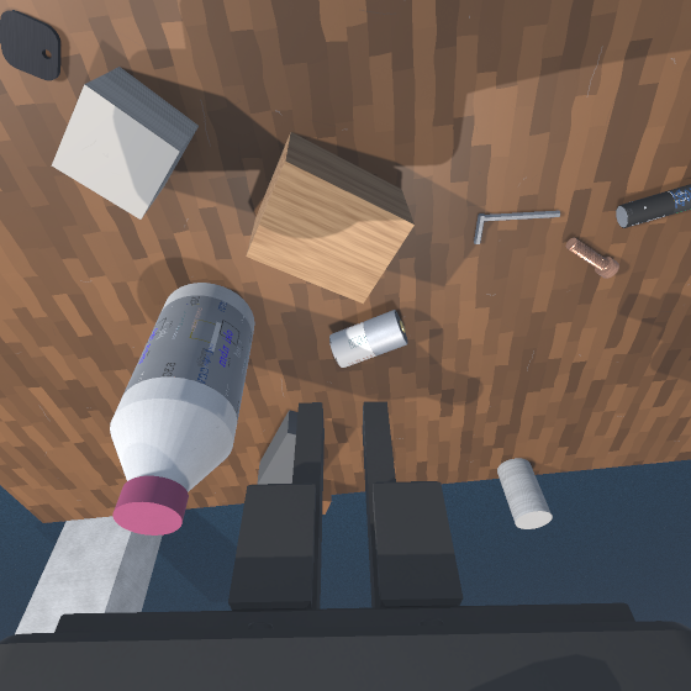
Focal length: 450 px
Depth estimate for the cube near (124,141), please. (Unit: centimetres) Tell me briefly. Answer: About 20 centimetres from the camera.
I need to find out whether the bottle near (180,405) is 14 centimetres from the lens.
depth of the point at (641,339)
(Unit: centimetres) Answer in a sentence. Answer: I'd estimate 35 centimetres.
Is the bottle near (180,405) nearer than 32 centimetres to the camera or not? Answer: Yes
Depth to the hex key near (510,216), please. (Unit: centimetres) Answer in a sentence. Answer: Its depth is about 27 centimetres.
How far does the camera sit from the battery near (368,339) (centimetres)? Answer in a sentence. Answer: Its depth is about 30 centimetres.
